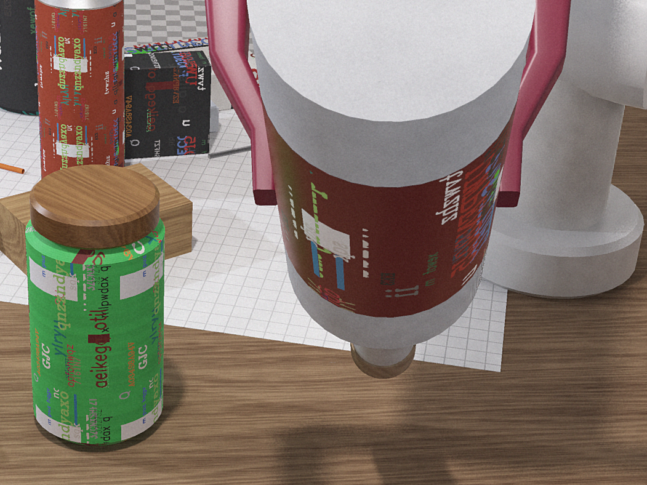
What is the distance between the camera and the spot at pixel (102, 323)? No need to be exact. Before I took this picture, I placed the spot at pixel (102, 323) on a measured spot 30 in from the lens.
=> 30 in.
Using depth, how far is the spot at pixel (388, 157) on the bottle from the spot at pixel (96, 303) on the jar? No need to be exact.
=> 14 in.
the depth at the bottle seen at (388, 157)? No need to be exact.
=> 18 in.
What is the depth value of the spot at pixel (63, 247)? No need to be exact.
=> 29 in.
